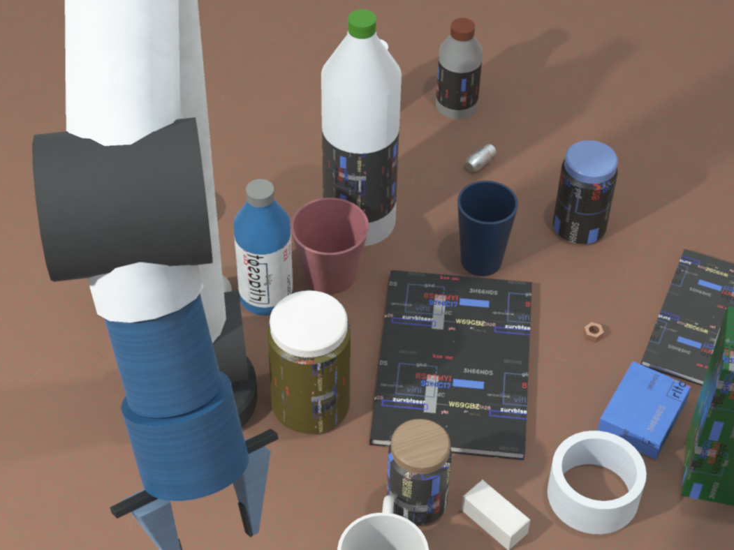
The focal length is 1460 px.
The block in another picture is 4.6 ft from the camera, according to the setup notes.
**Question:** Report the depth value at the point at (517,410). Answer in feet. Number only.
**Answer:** 5.2

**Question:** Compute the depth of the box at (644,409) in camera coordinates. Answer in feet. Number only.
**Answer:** 5.1

